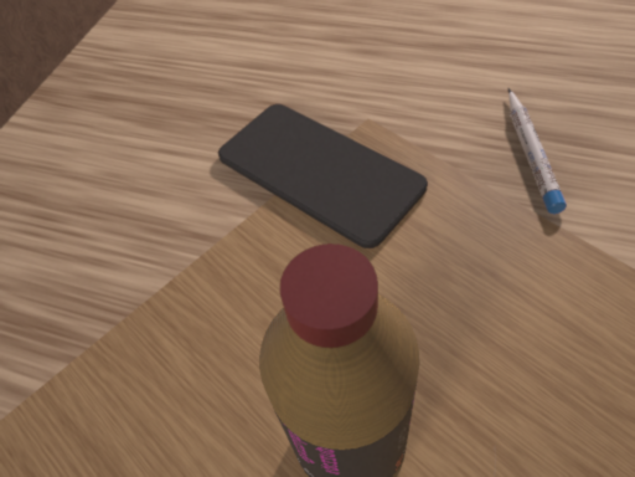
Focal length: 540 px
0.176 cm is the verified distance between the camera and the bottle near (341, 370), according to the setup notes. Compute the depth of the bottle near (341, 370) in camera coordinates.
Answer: It looks closer to 0.176 metres, so I'd double-check that 0.176 cm.
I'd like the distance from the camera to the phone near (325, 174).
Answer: 0.41 metres
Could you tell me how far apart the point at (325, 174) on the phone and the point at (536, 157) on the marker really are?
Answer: 0.155 metres
